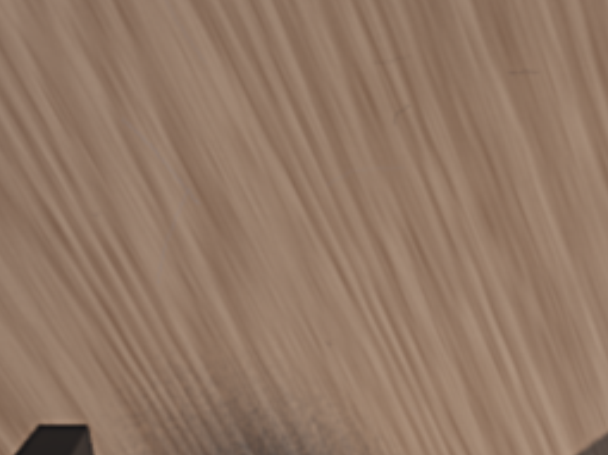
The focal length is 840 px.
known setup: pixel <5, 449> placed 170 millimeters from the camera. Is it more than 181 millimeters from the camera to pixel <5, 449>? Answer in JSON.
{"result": false}
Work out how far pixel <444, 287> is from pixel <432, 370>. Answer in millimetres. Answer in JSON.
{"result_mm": 17}
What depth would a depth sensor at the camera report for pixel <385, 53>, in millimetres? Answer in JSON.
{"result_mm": 135}
